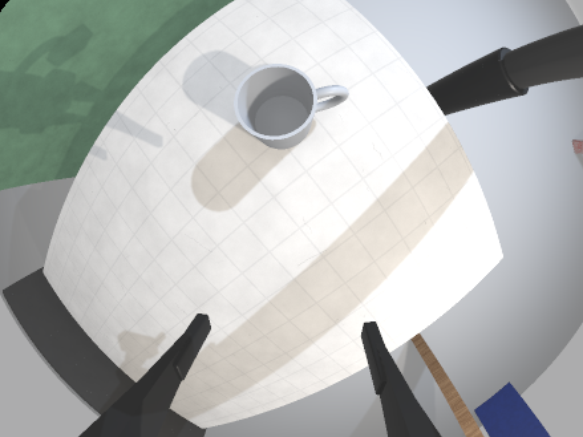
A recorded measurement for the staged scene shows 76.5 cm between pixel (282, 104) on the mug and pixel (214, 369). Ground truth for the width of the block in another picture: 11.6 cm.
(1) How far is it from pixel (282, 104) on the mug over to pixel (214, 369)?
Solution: 76.5 cm
